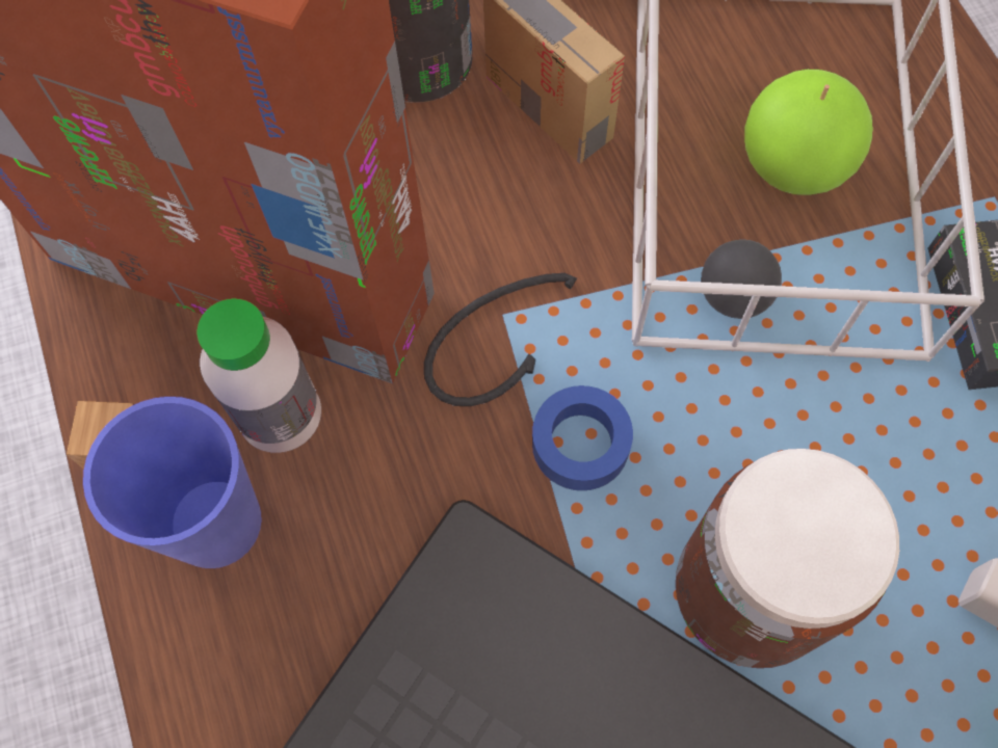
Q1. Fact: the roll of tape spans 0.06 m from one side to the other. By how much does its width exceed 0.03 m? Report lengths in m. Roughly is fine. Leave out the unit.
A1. 0.03

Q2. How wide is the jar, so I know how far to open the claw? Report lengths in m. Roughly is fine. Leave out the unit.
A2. 0.09

